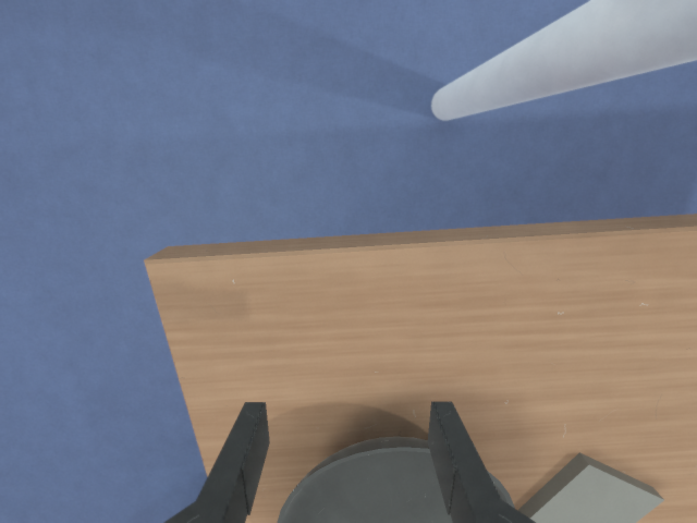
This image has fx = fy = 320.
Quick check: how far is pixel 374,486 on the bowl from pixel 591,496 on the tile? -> 15.7 cm
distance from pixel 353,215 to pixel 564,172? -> About 67.8 cm.
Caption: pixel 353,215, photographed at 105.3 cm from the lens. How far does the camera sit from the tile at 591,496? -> 23.2 cm.
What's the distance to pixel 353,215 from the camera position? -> Depth: 105.3 cm.
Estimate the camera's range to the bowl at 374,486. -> It's 23.4 cm away.
